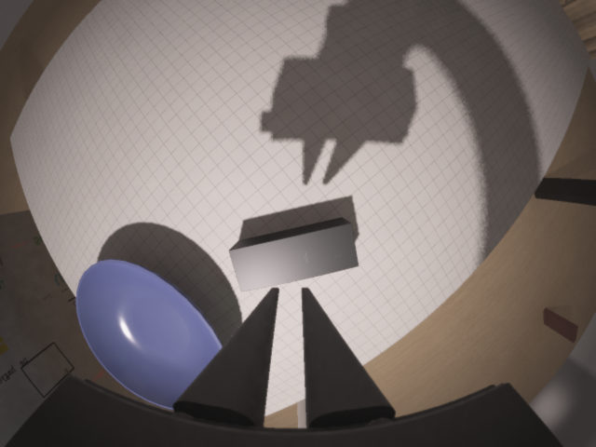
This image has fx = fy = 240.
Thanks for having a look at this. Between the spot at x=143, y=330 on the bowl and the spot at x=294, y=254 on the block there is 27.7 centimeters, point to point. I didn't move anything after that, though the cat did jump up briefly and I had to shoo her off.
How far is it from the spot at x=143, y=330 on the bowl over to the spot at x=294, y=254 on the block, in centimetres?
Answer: 27.7 centimeters
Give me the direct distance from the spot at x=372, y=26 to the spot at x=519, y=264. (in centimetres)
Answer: around 244.1 centimeters
